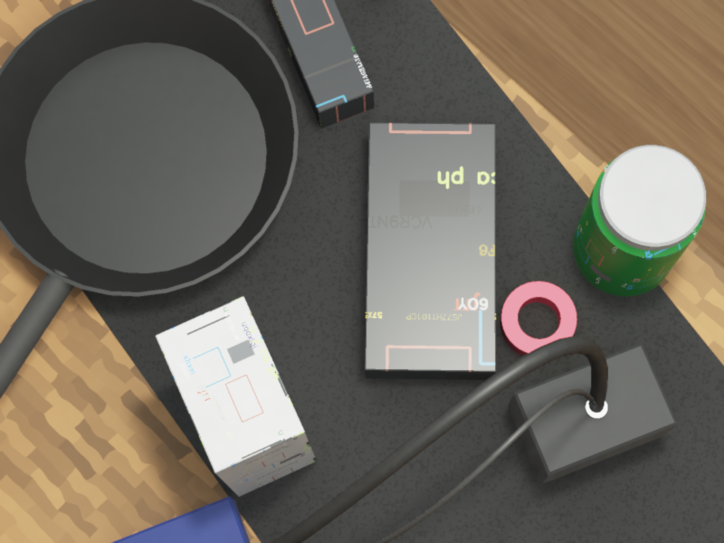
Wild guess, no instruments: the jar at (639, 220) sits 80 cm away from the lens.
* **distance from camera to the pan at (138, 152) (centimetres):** 122
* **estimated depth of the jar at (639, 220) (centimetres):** 105
